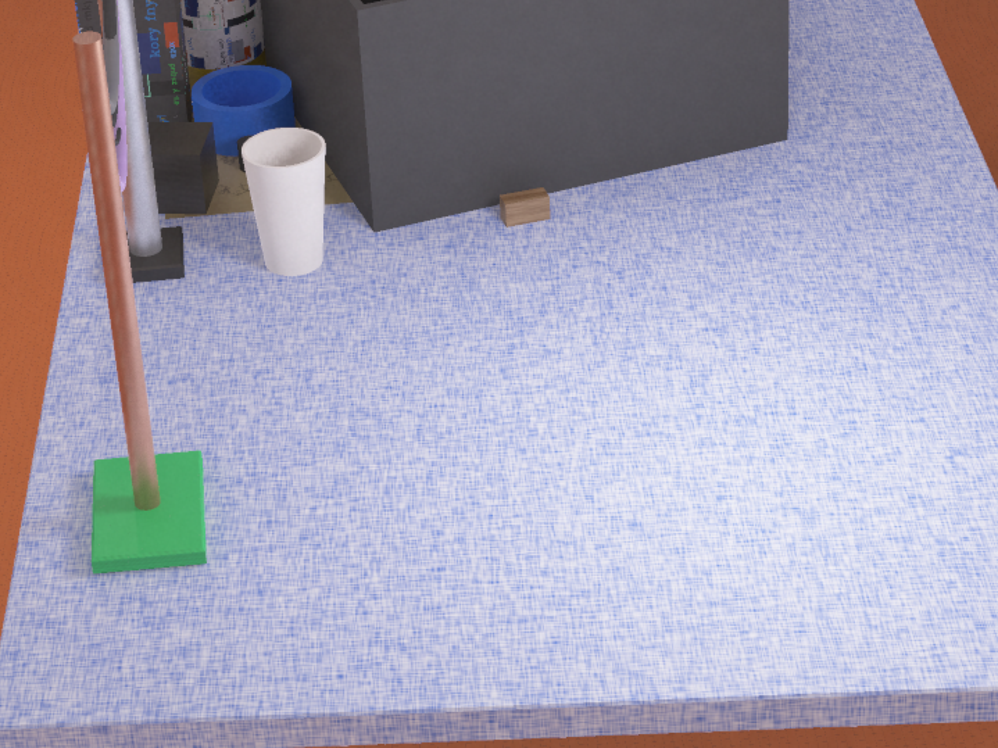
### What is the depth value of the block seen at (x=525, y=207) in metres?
2.32 metres

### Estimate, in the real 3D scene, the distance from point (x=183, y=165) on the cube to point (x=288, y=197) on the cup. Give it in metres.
0.16 metres

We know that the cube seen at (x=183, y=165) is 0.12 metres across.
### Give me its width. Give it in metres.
0.12 metres

